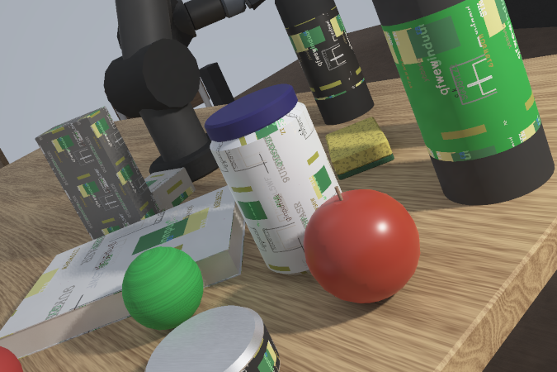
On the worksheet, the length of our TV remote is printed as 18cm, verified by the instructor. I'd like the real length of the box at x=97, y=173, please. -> approx. 14.5cm
